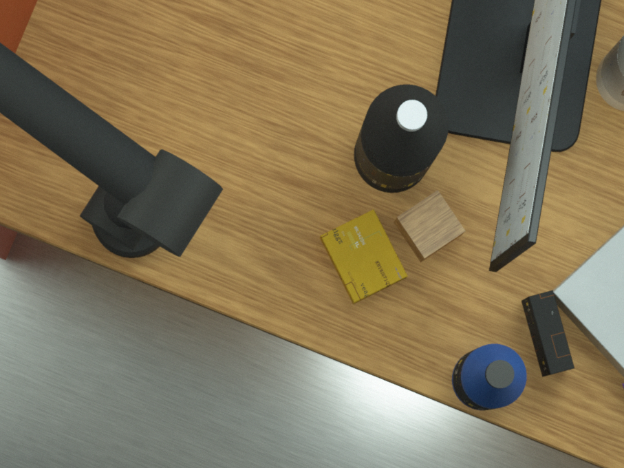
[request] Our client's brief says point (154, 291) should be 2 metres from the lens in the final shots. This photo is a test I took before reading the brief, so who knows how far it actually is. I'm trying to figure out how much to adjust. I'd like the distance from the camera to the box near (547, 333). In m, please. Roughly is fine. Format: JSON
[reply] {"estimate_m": 2.5}
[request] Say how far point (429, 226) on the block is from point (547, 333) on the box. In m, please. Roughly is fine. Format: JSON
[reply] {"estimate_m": 0.2}
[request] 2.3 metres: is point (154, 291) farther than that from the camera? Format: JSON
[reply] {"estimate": true}
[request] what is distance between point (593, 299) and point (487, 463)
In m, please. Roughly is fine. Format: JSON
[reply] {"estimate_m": 0.7}
